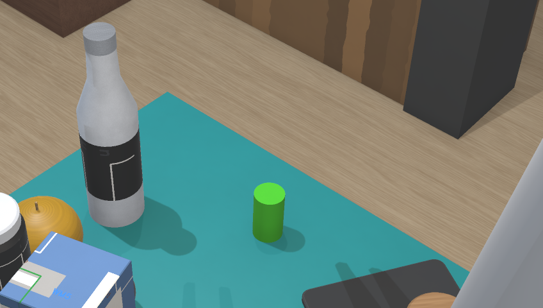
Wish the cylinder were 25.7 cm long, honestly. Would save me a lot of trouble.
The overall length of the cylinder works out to 6.4 cm.
